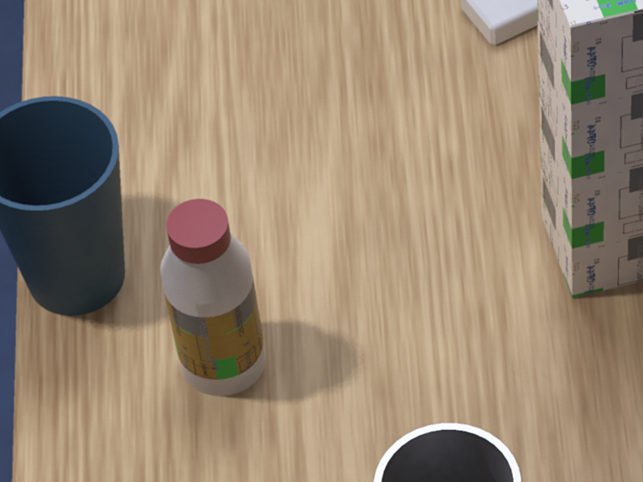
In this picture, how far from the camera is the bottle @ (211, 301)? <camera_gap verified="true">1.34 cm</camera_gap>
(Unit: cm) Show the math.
1.34 cm can't be right, so I'll go by the picture.
Physical size ≈ 4.4 cm
Opposite edges: (167, 306), (254, 288)
Size in the image = √((254 - 167)² + (306 - 288)²) = 89 px
Focal length ≈ 2710 px
Depth = focal length × physical size / size in the image = 2710 × 4.4 / 89 = 134.0 cm
